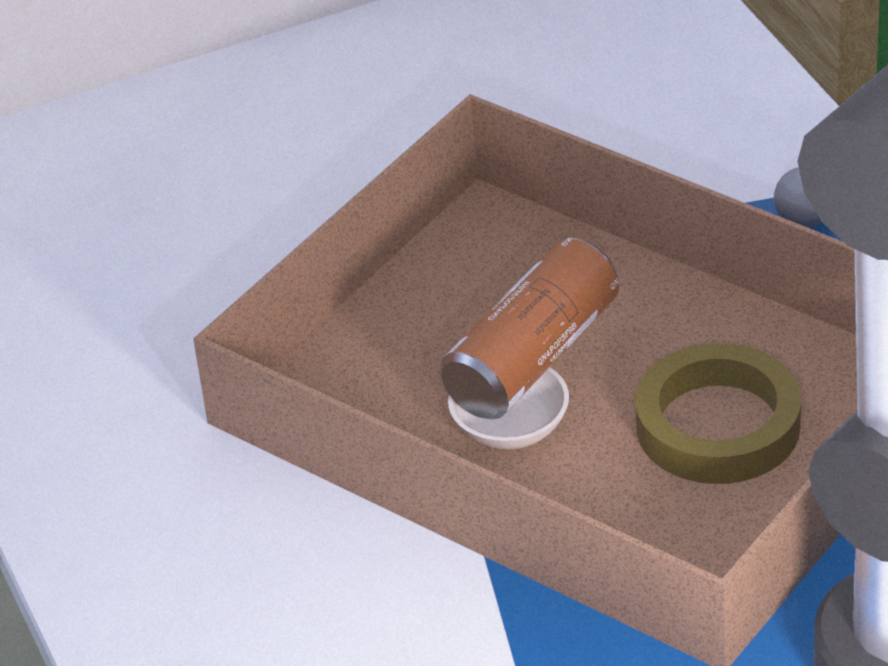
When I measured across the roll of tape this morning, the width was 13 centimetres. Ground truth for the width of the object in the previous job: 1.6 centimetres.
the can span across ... 6 centimetres
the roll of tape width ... 13 centimetres
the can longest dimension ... 17 centimetres
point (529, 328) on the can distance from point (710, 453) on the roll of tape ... 17 centimetres
